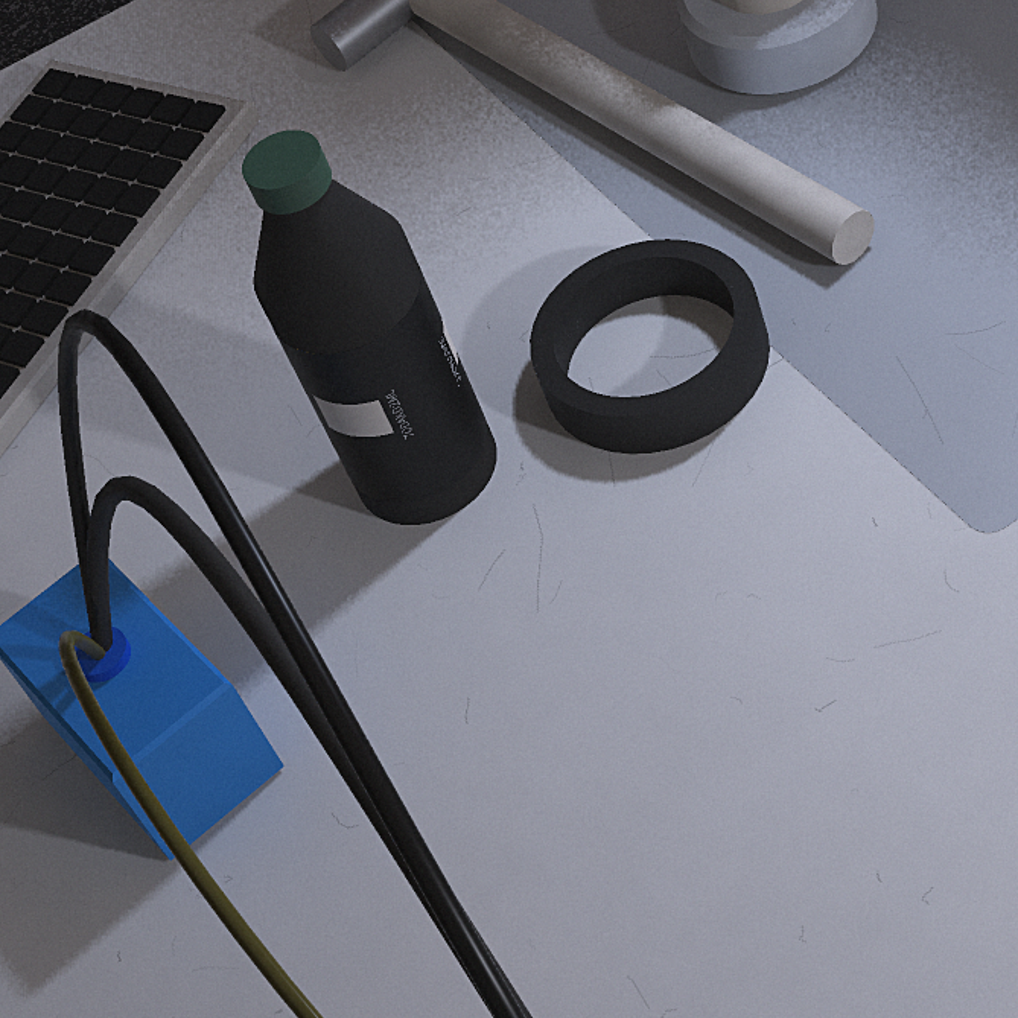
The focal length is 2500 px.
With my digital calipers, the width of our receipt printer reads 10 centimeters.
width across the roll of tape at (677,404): 9.4 centimeters.
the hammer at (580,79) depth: 112.9 centimeters.
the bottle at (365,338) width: 5.9 centimeters.
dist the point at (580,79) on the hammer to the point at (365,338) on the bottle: 24.4 centimeters.
